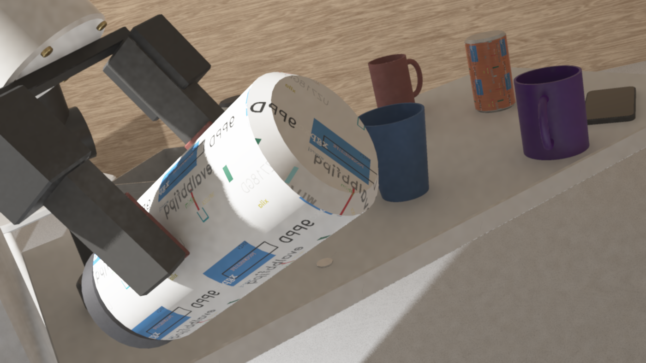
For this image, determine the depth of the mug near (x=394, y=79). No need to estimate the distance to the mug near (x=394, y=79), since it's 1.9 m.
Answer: 1.9 m.
